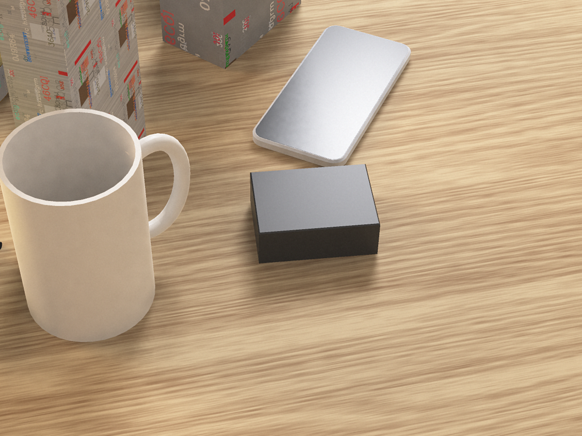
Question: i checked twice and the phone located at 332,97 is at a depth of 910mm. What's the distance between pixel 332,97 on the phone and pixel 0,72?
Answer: 252mm

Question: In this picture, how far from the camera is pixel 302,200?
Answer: 801mm

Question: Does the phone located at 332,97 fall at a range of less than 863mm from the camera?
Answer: No

